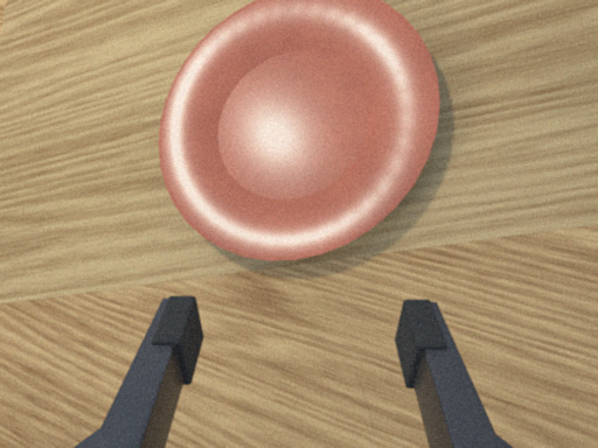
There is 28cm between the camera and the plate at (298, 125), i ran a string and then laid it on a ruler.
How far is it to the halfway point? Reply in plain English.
That comes to 14cm.
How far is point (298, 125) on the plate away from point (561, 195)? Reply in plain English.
Straight line: 17.1cm.
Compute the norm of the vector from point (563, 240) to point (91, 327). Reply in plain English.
33.1cm
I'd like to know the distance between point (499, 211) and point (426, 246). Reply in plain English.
It comes to 4.7cm.
